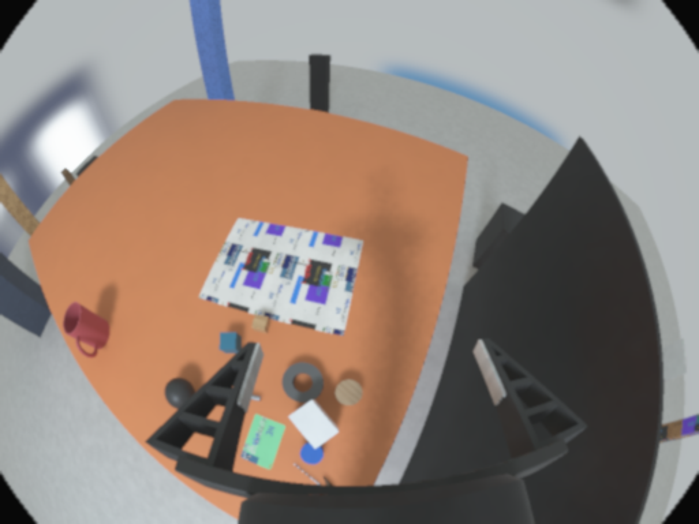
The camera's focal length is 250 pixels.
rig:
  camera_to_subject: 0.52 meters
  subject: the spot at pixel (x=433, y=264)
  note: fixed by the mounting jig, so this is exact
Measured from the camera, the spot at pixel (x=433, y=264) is 0.52 meters away.
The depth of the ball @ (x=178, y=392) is 0.3 meters.
